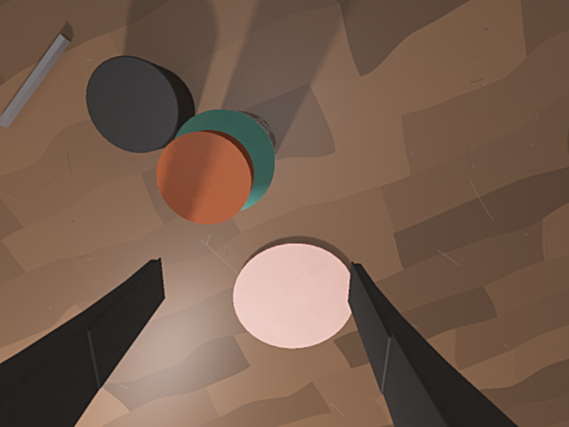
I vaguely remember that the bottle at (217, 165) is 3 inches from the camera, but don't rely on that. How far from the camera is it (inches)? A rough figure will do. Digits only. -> 4
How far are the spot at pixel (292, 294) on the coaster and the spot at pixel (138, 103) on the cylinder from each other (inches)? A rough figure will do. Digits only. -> 7
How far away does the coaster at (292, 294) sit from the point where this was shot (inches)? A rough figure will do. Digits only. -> 9
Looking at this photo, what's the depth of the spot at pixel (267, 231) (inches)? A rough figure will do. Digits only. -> 9
